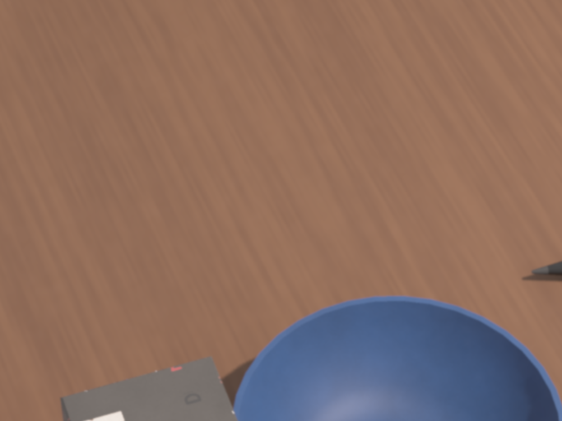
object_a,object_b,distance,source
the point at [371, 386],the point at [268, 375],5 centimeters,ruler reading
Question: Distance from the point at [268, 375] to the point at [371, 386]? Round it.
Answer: 5 centimeters.

